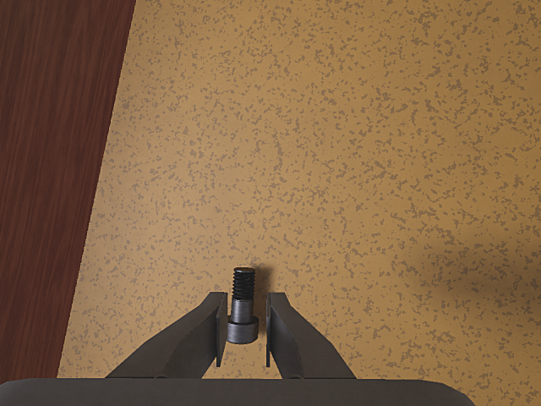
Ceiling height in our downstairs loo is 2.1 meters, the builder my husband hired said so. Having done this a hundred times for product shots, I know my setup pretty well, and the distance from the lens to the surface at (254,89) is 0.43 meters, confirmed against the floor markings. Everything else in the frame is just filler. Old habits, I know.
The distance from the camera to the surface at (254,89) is 0.43 meters.
